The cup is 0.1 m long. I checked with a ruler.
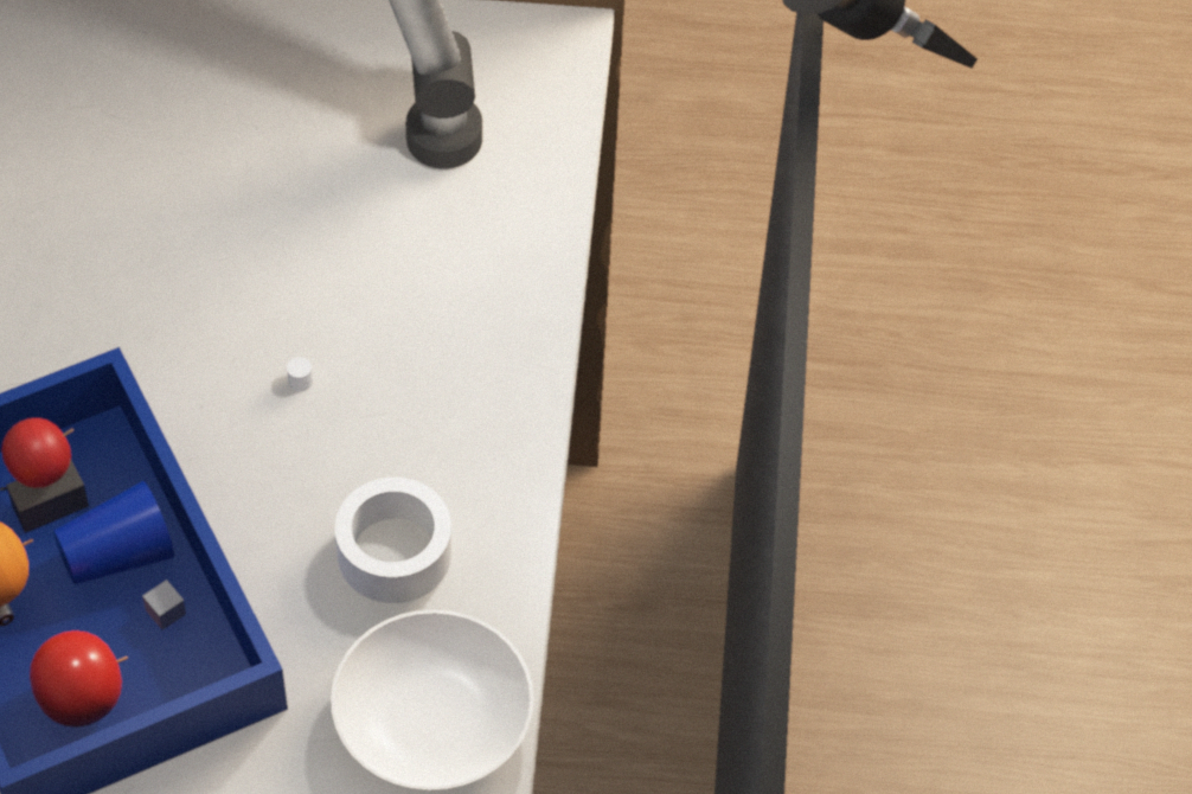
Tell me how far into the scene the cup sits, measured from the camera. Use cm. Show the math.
True size ≈ 10.0 cm (given)
Edges: (61, 558), (161, 518)
Size in the image = sqrt((161 - 61)^2 + (558 - 518)^2) = 108 px
Focal length ≈ 2790 px
Distance from the camera = focal length * true size / size in the image = 2790 * 10.0 / 108 = 258.3 cm
